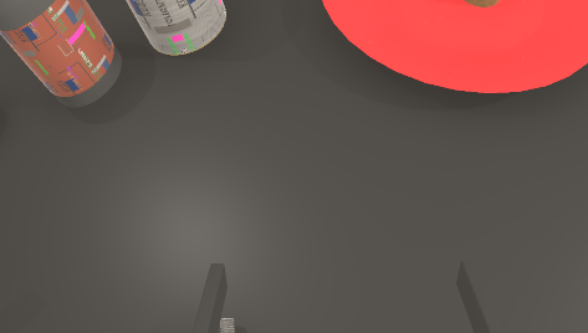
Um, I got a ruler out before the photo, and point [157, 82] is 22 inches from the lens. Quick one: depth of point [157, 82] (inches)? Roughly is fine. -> 22 inches.
